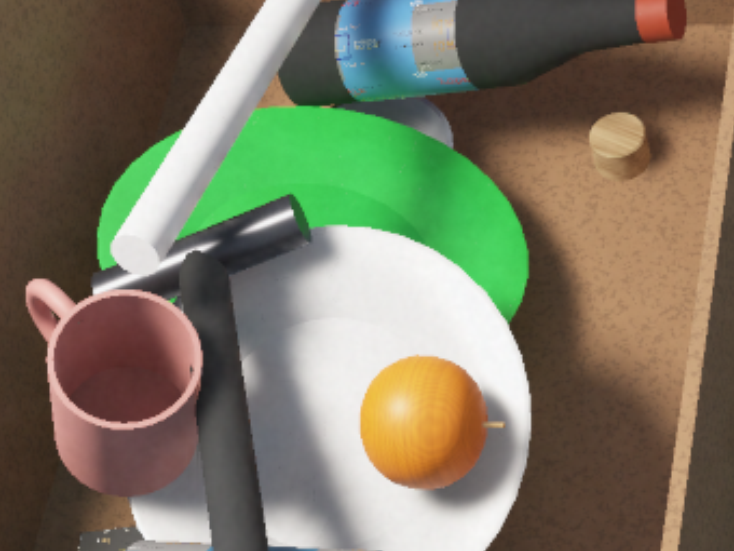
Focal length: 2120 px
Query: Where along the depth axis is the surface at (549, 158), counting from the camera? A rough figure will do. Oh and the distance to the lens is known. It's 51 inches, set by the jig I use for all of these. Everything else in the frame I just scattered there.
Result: 51 inches
